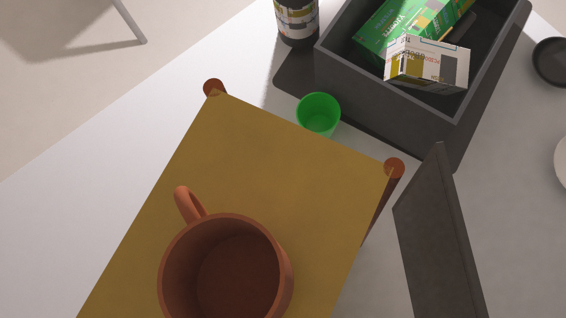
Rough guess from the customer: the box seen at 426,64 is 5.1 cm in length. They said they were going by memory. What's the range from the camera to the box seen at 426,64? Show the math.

True span ≈ 13.9 cm
Endpoints: (386, 55), (468, 73)
Span in pixels = √((468 - 386)² + (73 - 55)²) = 84 px
Focal length ≈ 510 px
Distance from the camera = focal length · true span / span in pixels = 510 · 13.9 / 84 = 84.4 cm
